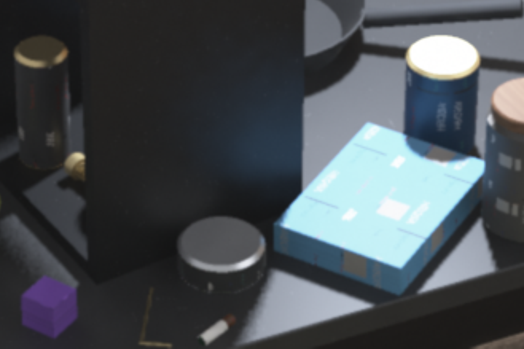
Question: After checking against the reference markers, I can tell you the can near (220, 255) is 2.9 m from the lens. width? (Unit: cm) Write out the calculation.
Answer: Distance from the camera ≈ 290.0 cm (from the question)
Edge pixels: (177, 255), (263, 255)
Span in the image = 263 - 177 = 86 px
Focal length ≈ 2980 px
Real span = distance from the camera × span in the image / focal length = 290.0 × 86 / 2980 = 8.4 cm
